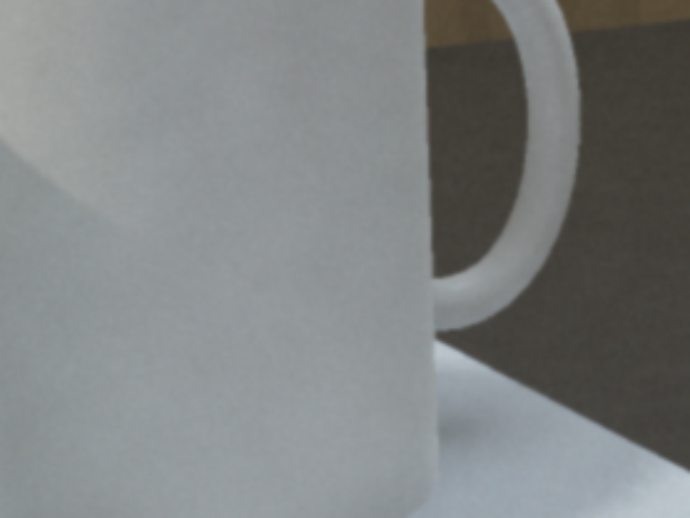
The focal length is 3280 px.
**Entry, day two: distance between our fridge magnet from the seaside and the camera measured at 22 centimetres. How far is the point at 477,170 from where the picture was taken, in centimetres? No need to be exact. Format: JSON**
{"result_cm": 397}

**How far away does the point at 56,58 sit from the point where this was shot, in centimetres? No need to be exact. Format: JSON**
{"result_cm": 56}

